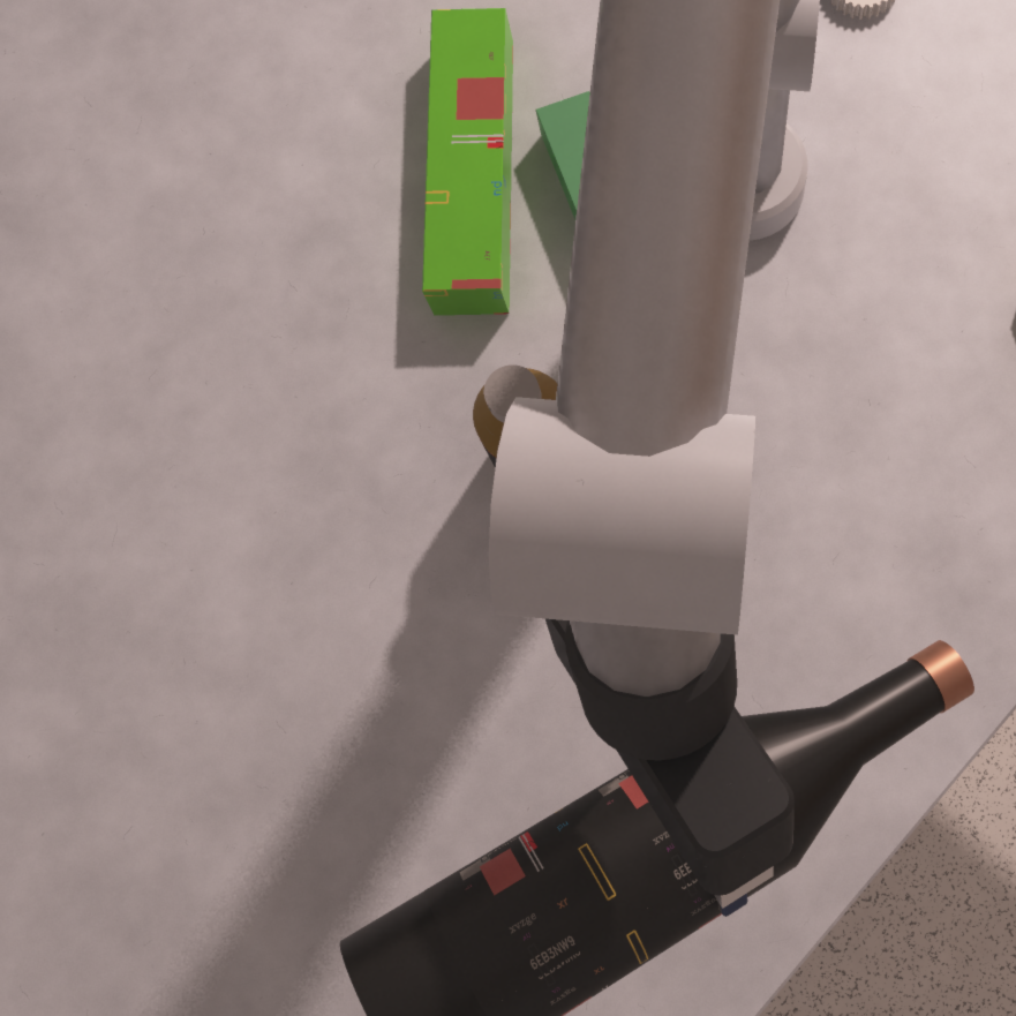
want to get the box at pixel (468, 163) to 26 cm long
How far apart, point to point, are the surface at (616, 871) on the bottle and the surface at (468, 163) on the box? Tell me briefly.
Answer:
48.7 cm or so.
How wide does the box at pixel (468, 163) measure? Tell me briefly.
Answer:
roughly 5.4 cm
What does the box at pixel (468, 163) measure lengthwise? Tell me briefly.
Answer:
Around 20.6 cm long.
